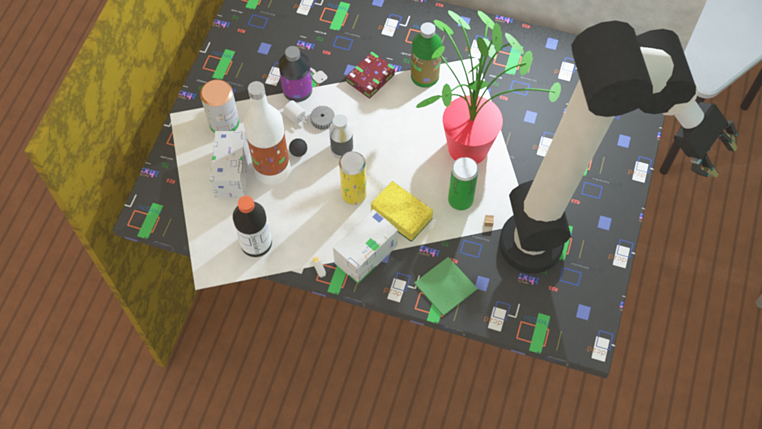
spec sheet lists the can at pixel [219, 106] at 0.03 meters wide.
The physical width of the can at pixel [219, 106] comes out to 0.03 meters.
